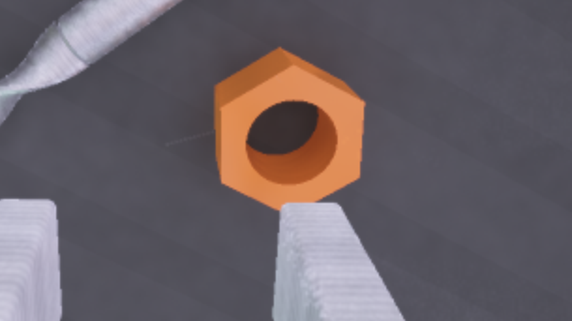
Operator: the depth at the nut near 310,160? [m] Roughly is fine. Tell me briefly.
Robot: Around 0.12 m.
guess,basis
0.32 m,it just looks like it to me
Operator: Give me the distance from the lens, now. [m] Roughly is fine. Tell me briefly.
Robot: It's roughly 0.12 m from the lens.
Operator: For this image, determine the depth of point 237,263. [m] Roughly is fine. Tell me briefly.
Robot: Estimated at 0.13 m.
